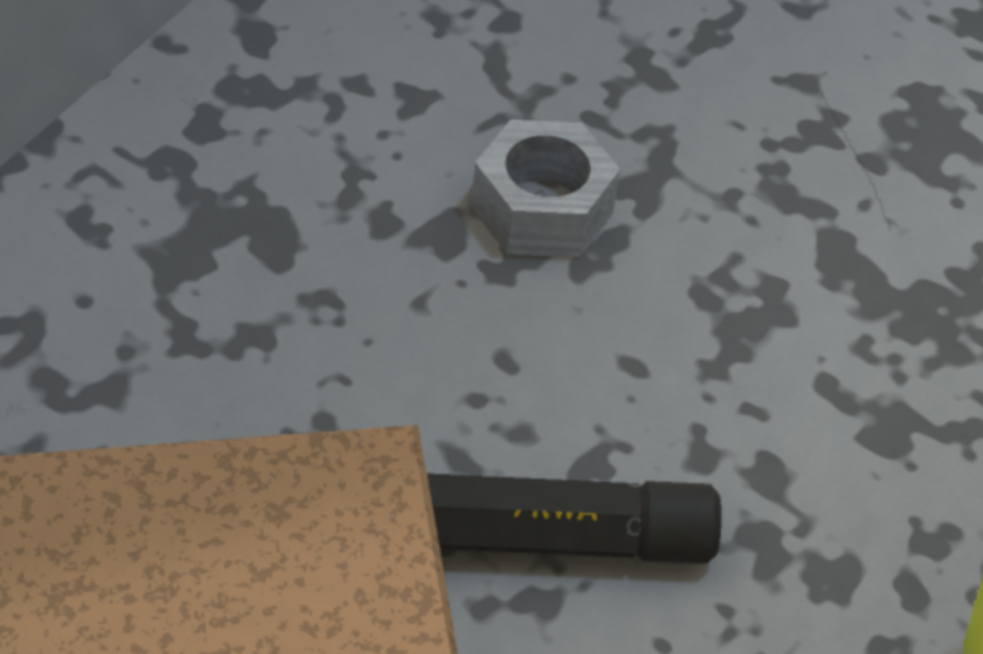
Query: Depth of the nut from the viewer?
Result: Around 37.5 centimeters.
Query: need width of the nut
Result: Looks like 1.8 centimeters.
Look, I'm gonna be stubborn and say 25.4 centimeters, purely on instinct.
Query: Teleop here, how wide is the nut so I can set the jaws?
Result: 1.8 centimeters
